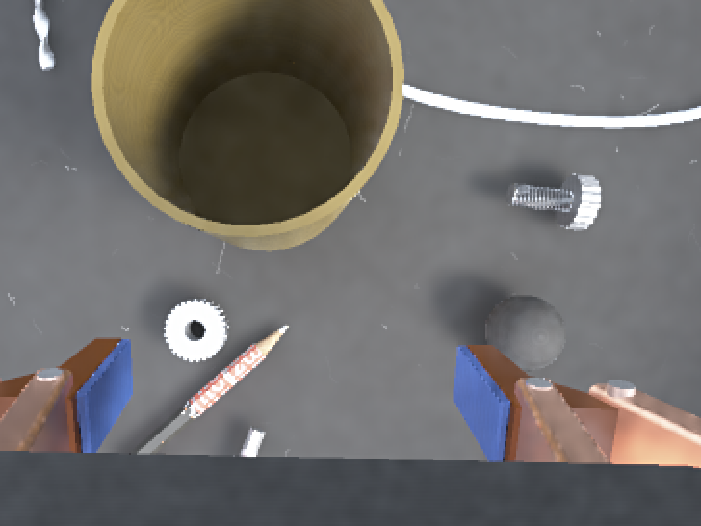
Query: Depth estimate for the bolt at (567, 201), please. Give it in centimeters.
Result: 25.9 centimeters
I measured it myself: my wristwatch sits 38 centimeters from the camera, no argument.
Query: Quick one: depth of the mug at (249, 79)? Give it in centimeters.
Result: 25.7 centimeters
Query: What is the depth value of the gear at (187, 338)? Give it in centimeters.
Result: 24.4 centimeters
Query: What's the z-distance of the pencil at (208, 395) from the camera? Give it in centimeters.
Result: 24.9 centimeters
